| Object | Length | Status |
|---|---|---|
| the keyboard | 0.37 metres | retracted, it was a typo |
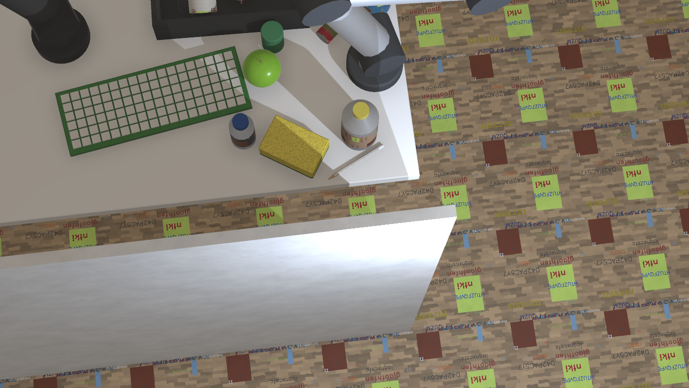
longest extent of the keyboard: 0.36 metres
